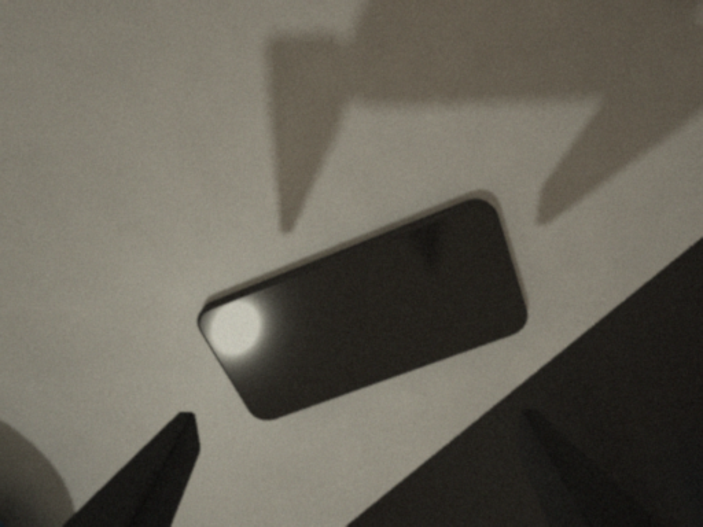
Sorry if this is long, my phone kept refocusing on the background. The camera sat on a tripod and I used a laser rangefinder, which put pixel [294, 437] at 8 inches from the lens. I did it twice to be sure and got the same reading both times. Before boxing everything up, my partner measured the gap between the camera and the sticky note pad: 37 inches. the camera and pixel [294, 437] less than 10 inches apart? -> yes
